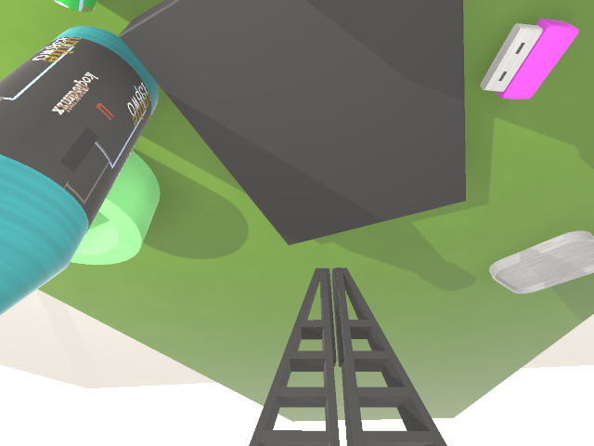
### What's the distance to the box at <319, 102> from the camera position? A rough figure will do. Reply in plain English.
Estimated at 17 cm.

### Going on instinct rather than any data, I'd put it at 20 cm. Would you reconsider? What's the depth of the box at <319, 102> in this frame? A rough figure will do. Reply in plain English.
Looks like 17 cm.

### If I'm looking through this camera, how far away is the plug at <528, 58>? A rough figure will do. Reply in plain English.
That's 16 cm.

